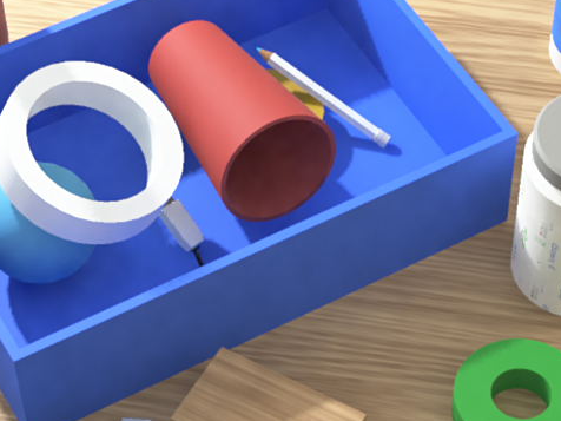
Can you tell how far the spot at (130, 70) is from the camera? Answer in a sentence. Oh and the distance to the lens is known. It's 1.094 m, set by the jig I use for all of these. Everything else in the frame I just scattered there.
That's given as 1.094 m.

